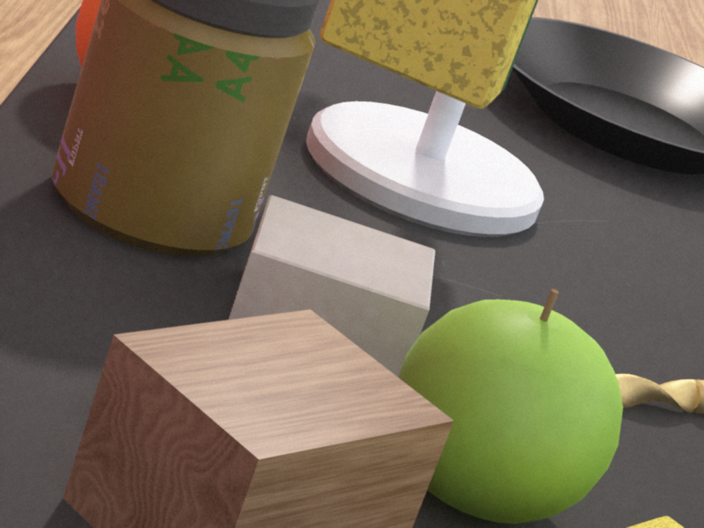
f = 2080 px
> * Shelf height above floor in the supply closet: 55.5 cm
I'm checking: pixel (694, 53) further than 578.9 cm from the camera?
No.
